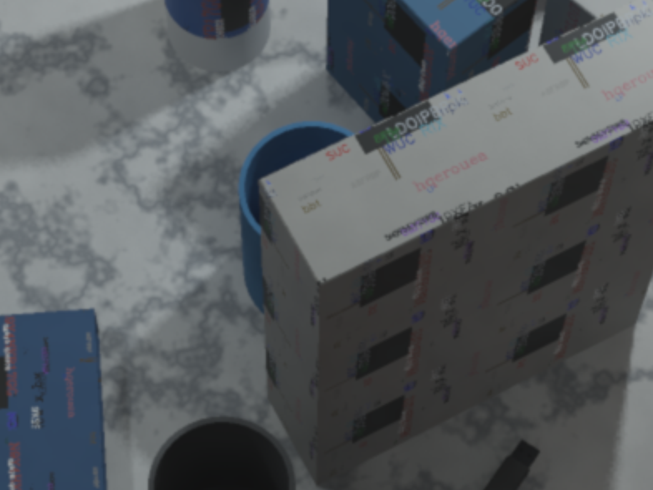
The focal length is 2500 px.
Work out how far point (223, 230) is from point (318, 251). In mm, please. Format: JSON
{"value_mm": 321}
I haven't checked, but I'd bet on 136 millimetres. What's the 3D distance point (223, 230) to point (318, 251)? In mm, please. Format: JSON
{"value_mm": 321}
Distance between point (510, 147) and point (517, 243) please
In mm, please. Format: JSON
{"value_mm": 71}
